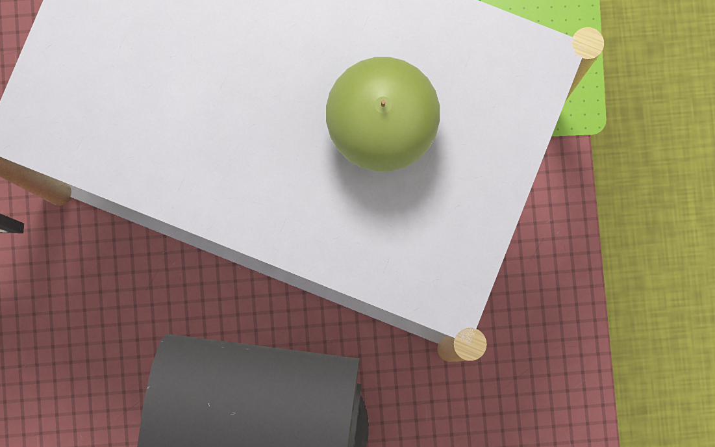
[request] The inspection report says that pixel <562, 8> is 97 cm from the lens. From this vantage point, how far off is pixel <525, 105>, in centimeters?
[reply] roughly 76.6 cm
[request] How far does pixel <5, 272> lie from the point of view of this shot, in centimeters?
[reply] roughly 95.7 cm
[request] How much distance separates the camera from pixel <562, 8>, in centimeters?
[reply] 97 cm
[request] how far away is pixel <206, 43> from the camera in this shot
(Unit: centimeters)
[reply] roughly 77.1 cm
